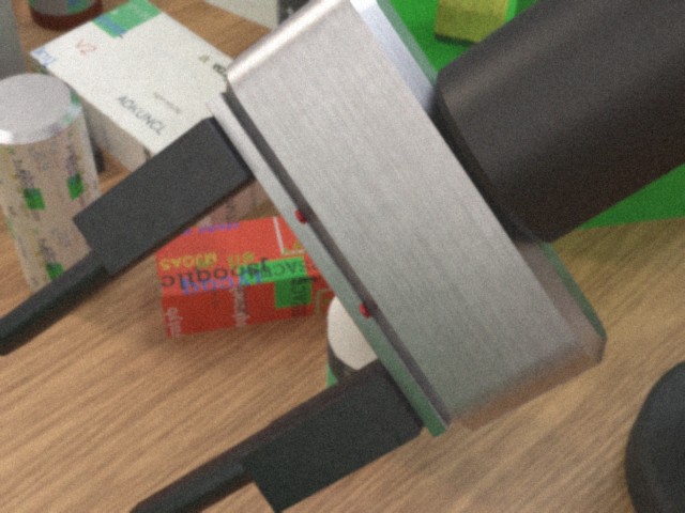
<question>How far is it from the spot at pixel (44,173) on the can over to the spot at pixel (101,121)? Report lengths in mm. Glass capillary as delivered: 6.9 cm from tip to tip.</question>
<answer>152</answer>
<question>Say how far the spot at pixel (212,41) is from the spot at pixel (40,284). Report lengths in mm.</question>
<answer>263</answer>
